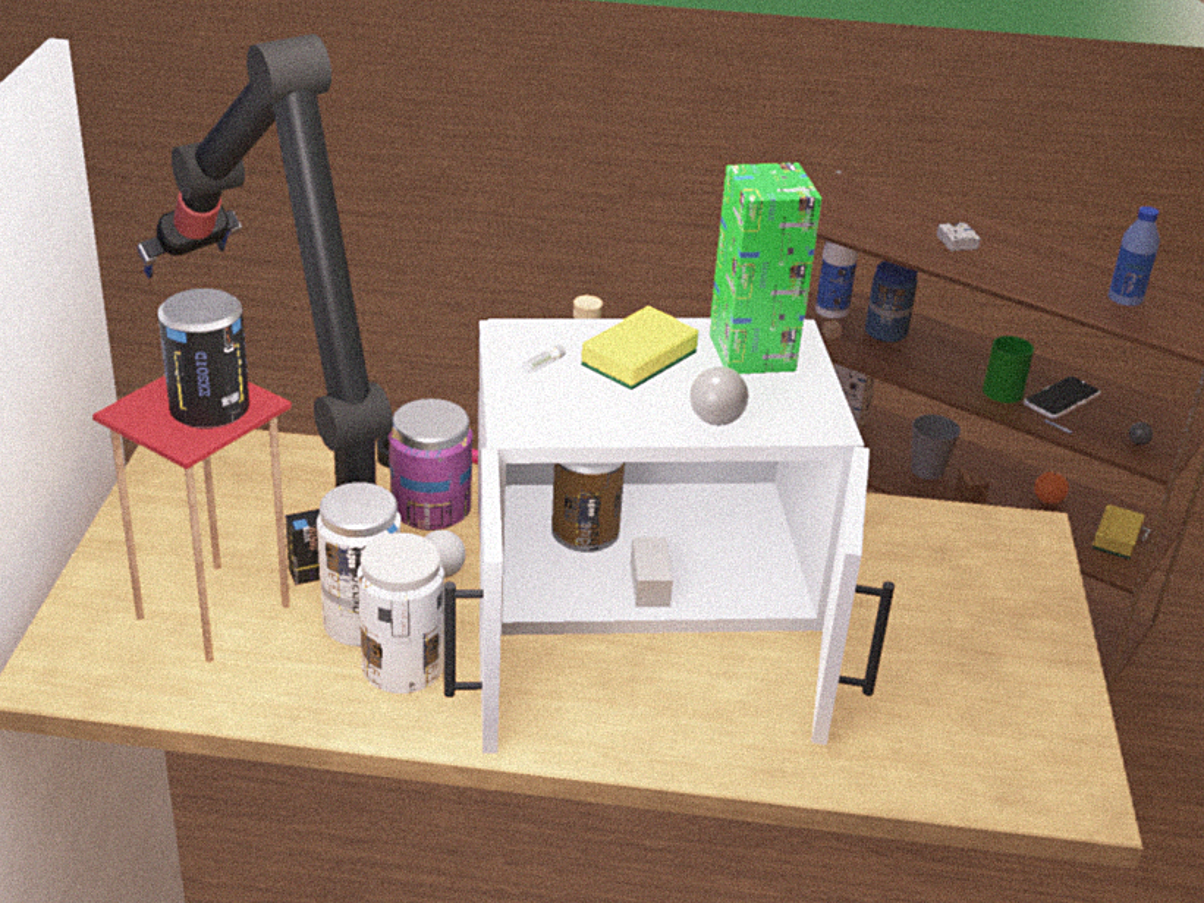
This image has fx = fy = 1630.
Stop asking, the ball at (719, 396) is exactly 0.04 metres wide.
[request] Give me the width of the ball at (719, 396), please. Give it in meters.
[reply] 0.04
